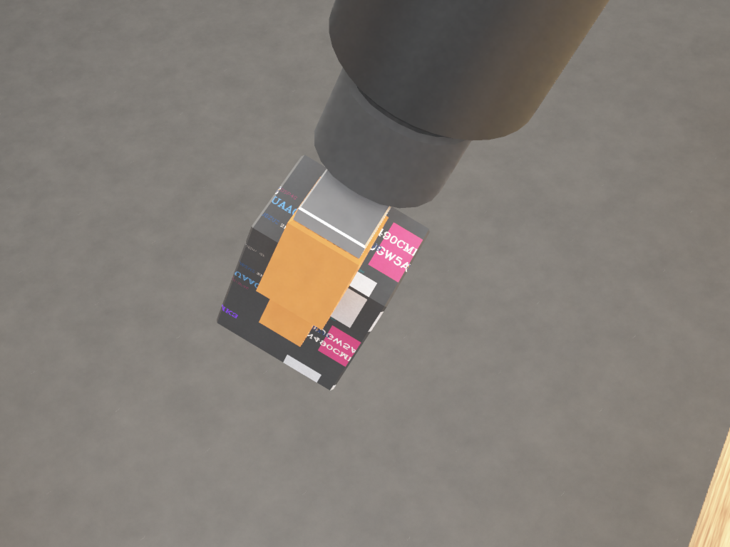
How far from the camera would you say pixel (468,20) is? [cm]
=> 26.4 cm
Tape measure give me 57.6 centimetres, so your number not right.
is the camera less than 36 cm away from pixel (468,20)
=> nope
